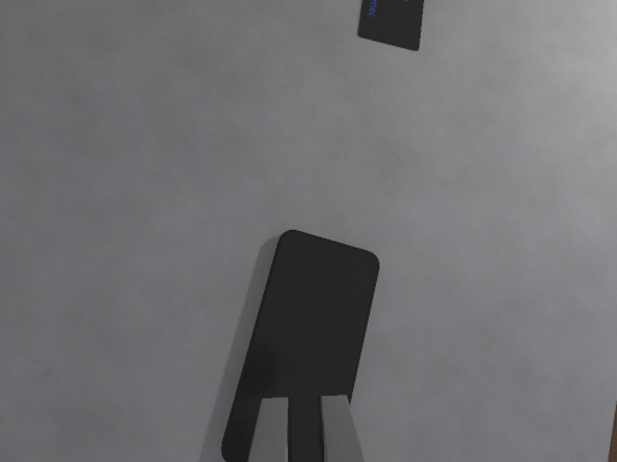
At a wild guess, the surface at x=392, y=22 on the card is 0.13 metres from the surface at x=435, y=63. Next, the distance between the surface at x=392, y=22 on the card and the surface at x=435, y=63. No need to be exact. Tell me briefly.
About 0.05 metres apart.
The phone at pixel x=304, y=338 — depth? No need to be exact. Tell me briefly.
0.28 metres from the camera.
